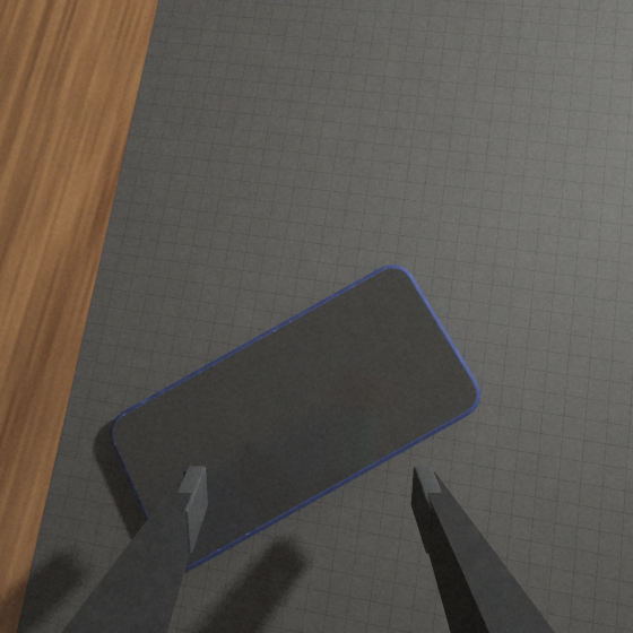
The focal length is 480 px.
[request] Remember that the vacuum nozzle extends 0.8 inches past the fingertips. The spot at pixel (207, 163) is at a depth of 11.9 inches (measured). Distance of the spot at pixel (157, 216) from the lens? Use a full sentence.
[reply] The z-distance from the camera to the spot at pixel (157, 216) is 11.8 inches.
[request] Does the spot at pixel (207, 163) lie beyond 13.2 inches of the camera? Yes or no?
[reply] No.
